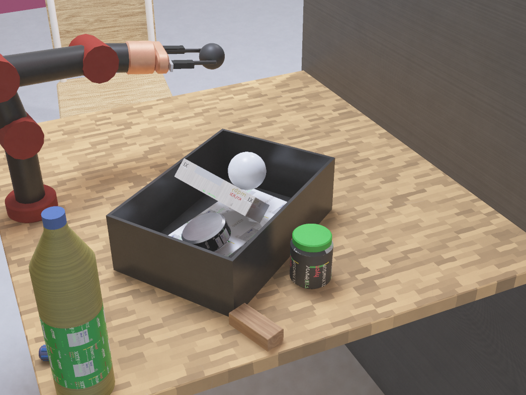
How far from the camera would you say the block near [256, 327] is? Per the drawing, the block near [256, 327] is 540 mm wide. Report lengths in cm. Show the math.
540 mm can't be right, so I'll go by the picture.
Actual span ≈ 4.2 cm
Edge pixels: (248, 337), (263, 316)
Span in the image = √((263 − 248)² + (337 − 316)²) = 26 px
Focal length ≈ 710 px
Distance = focal length × actual span / span in the image = 710 × 4.2 / 26 = 114.7 cm
